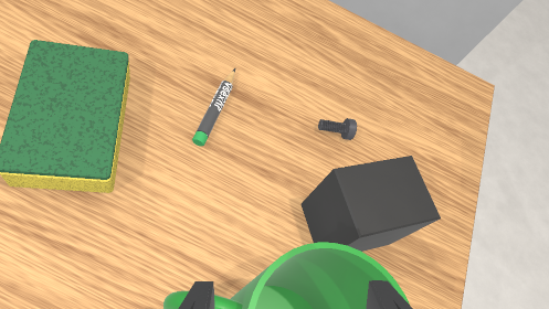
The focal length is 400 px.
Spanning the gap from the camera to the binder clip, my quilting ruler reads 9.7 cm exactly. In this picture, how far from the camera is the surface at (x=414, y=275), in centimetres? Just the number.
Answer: 32.8
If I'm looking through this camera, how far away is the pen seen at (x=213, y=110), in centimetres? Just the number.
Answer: 33.6
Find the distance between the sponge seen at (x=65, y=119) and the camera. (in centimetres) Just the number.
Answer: 27.6
